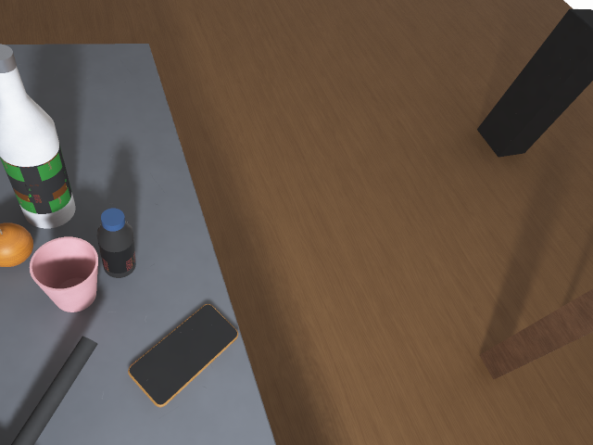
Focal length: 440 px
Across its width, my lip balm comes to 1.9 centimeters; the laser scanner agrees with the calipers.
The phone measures 7 centimeters across.
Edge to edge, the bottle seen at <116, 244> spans 5 centimeters.
